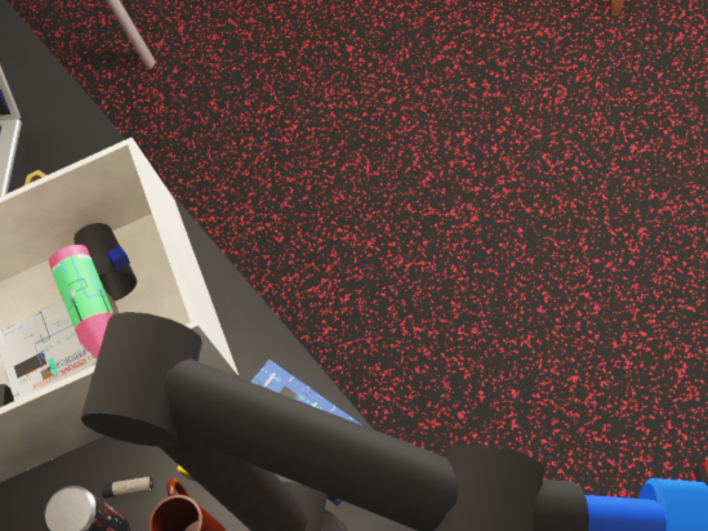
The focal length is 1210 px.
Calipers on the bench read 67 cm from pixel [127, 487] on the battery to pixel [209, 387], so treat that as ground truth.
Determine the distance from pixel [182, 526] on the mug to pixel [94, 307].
Straight line: 29.7 cm.

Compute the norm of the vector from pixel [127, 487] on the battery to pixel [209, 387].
I get 67 cm.

